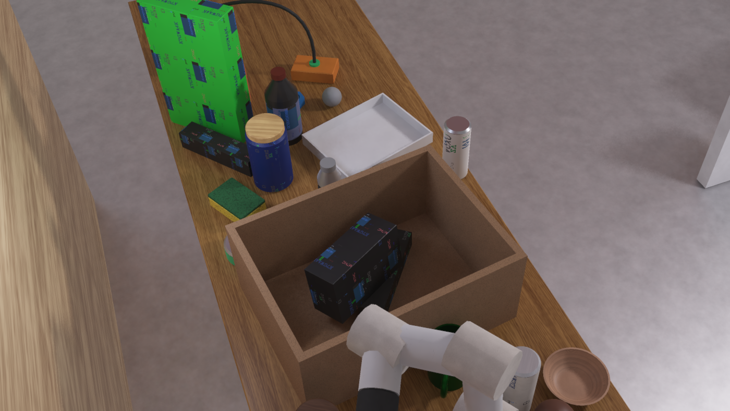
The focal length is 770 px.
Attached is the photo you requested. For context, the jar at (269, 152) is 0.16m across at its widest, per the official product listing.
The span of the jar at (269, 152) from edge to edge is 0.16m.
